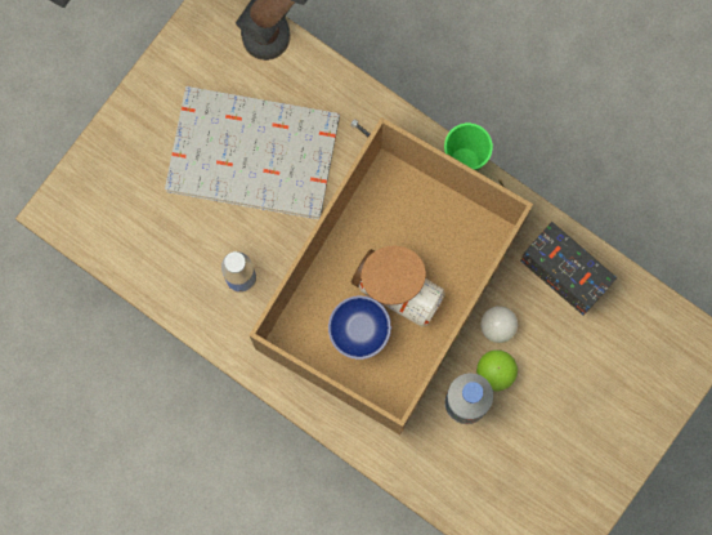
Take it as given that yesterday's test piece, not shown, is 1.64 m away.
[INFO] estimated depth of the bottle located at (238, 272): 2.71 m
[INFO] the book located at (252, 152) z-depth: 2.86 m
